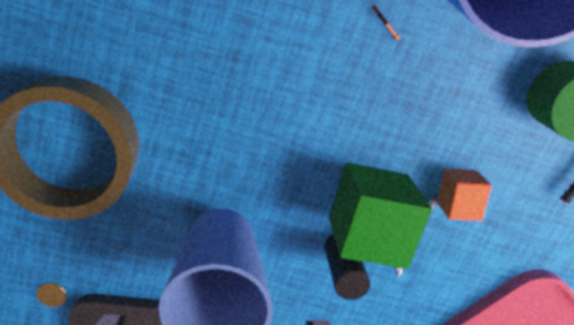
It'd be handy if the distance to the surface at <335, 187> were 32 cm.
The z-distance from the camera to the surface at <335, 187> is 34.9 cm.
